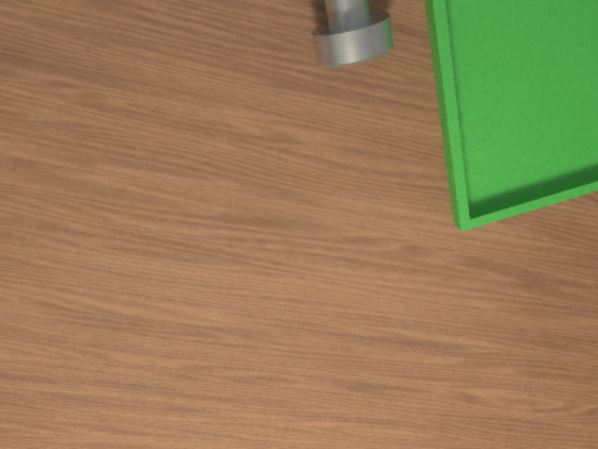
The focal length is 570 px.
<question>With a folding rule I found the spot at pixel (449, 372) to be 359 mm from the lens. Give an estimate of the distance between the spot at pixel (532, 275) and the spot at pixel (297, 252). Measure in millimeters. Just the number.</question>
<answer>140</answer>
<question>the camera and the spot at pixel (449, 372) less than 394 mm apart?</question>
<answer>Yes.</answer>
